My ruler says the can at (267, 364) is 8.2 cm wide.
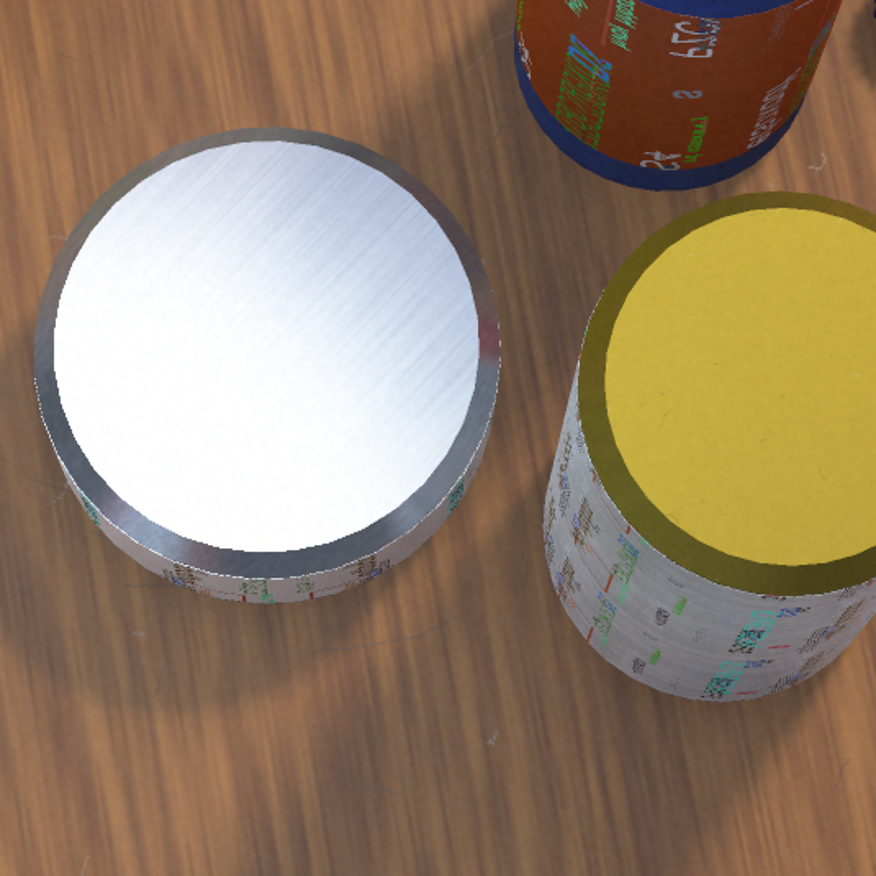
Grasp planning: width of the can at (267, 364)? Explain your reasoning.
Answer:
Real size = 8.2 cm (from the question)
Answer: 8.2 cm
